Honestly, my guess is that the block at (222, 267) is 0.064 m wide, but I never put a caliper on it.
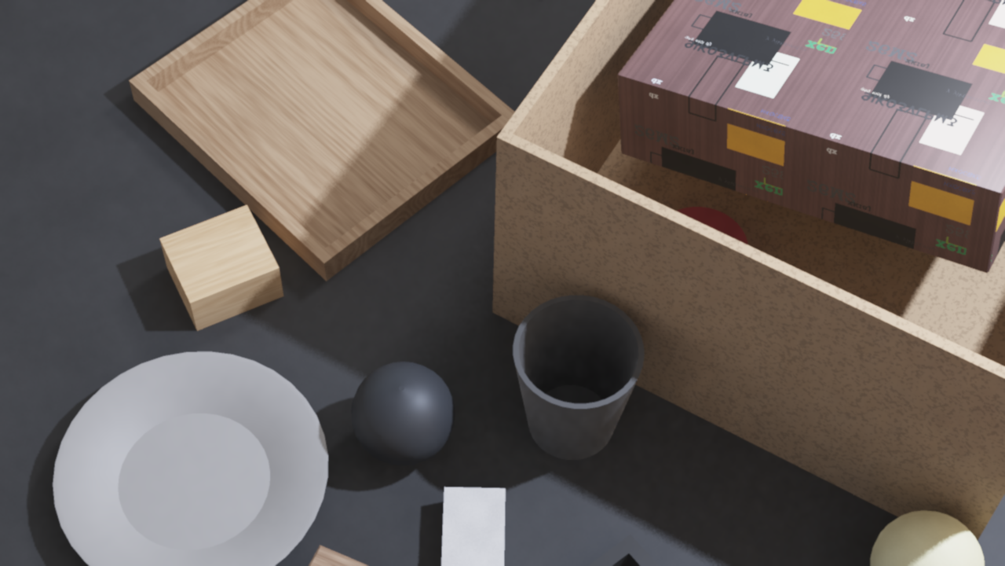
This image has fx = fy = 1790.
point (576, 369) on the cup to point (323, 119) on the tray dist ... 0.242 m
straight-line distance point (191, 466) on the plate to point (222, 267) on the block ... 0.117 m
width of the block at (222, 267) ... 0.057 m
